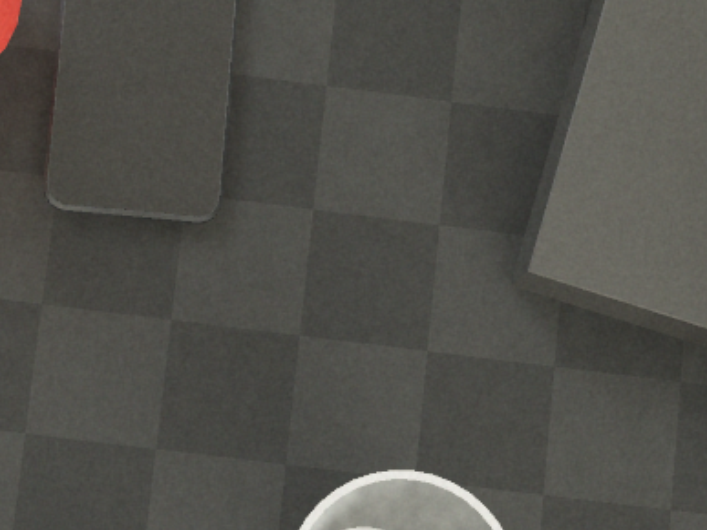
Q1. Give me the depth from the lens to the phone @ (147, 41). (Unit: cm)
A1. 86.5 cm

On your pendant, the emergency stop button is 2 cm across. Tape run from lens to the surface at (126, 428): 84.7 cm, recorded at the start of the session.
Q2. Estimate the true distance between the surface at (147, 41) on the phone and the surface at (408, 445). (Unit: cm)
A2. 19.2 cm

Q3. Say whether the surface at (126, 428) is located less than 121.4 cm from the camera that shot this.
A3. Yes

